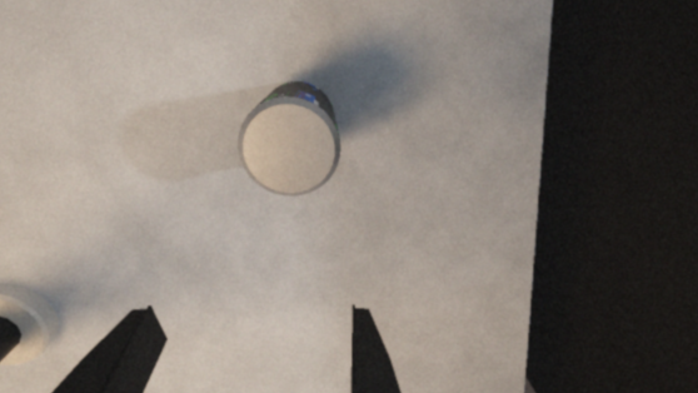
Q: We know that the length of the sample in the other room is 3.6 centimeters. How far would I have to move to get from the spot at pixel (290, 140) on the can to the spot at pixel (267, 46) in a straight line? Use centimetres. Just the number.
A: 13.6
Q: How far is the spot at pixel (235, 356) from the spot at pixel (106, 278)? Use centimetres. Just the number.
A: 16.3
